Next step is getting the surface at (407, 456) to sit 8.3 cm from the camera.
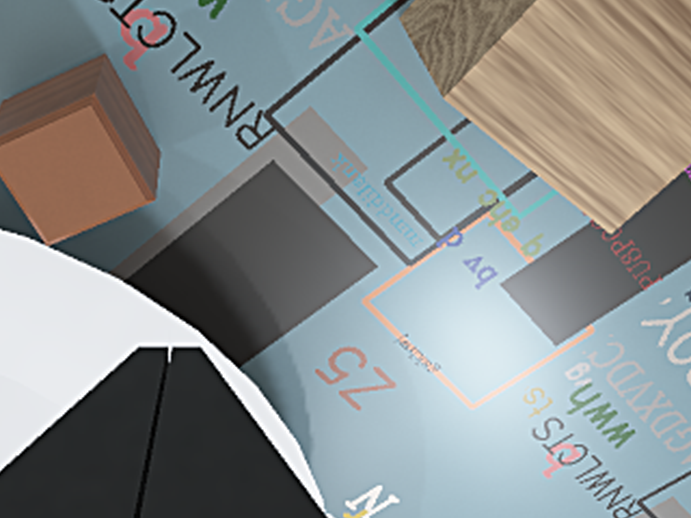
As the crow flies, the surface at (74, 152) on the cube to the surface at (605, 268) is 12.8 cm.
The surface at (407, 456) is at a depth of 25.2 cm.
